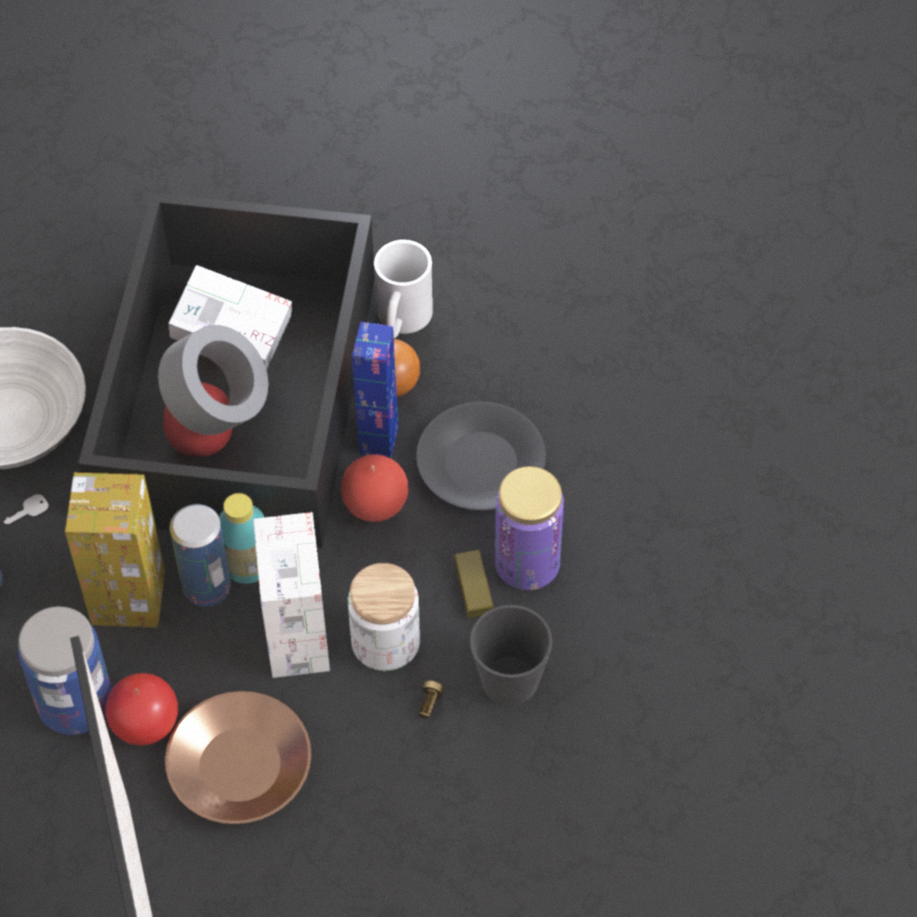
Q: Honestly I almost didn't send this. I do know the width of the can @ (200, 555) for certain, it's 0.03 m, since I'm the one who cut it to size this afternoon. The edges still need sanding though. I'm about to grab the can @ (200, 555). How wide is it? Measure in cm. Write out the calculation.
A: Real size = 3.0 cm, as given
There's nothing to calculate: the width is 3.0 cm.
